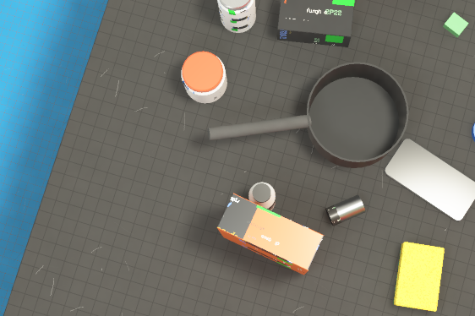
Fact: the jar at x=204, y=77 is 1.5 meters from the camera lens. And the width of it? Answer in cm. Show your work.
Distance ≈ 150.0 cm (from the question)
Opposite edges: (183, 84), (224, 70)
Span in pixels = √((224 − 183)² + (84 − 70)²) = 43 px
Focal length ≈ 1050 px
Real span = distance × span in pixels / focal length = 150.0 × 43 / 1050 = 6.1 cm
